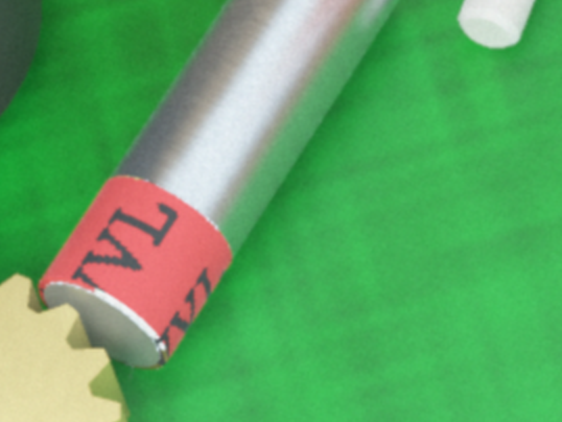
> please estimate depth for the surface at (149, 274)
The surface at (149, 274) sits about 574 millimetres away.
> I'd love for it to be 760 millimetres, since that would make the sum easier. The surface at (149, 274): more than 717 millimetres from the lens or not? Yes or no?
no
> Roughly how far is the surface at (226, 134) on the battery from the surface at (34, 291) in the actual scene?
Roughly 35 millimetres in a straight line.
